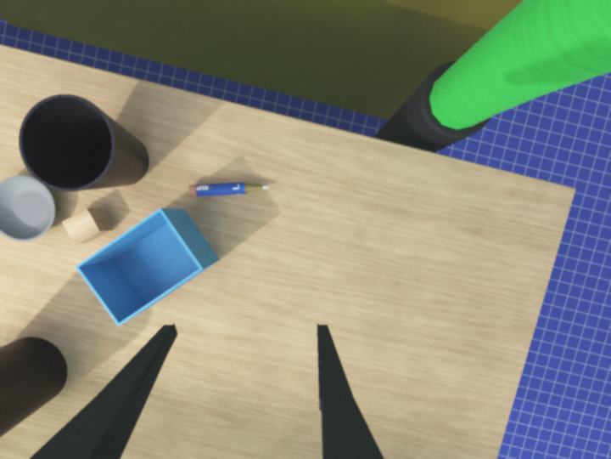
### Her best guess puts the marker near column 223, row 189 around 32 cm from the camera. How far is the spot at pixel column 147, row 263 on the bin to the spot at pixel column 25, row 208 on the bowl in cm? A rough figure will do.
16 cm.

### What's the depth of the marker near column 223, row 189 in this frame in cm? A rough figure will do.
35 cm.

